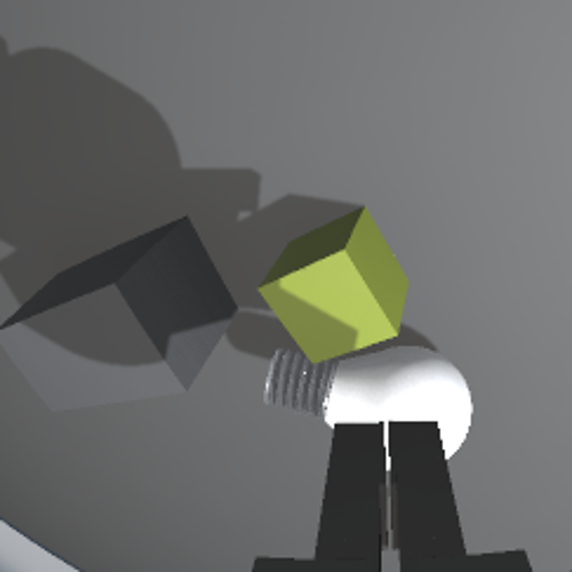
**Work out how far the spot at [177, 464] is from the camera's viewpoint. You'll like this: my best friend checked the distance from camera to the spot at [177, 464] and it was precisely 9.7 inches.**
9.7 inches

